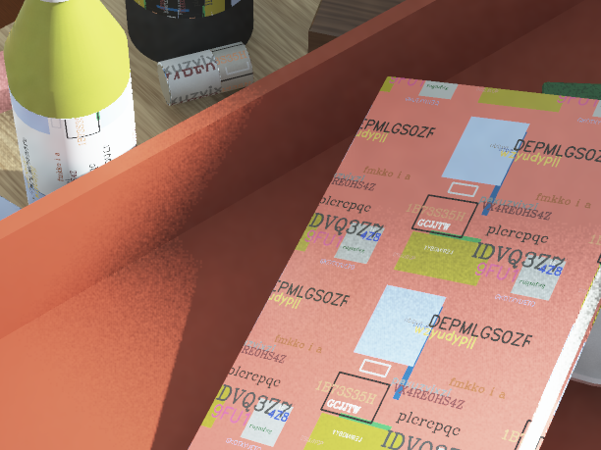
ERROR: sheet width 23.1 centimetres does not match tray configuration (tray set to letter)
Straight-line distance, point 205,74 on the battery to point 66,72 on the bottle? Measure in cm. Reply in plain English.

Somewhere around 17.2 centimetres.

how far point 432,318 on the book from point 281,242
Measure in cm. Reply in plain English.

Around 14.7 centimetres, point to point.

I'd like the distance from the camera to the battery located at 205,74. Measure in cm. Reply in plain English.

Estimated at 90.8 centimetres.

